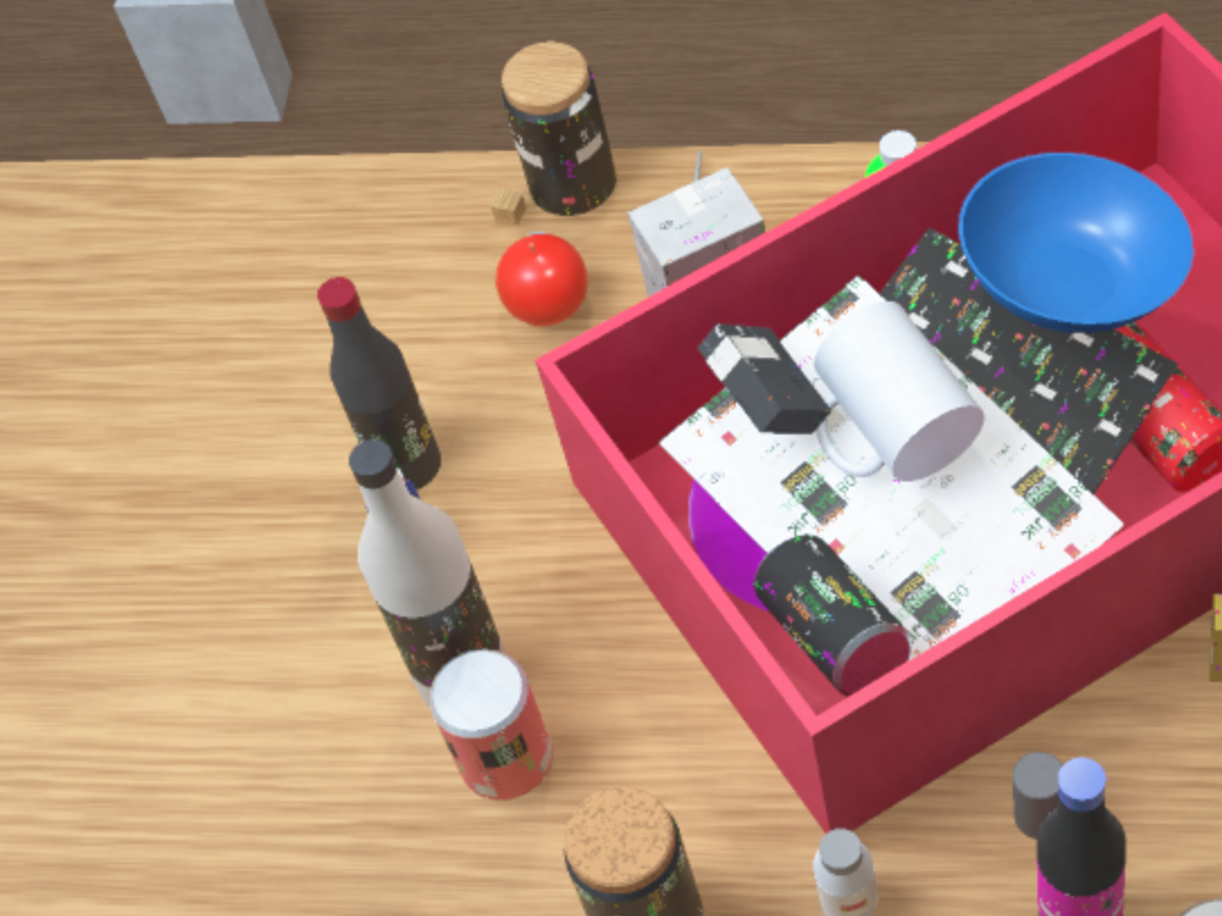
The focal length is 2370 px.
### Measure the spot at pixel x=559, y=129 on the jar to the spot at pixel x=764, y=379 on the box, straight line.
Approximately 0.38 m.

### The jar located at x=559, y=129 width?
About 0.08 m across.

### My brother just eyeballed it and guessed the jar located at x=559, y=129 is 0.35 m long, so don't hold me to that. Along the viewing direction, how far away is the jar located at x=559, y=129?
Somewhere near 2.03 m.

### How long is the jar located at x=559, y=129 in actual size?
I'd put the jar located at x=559, y=129 at 0.15 m.

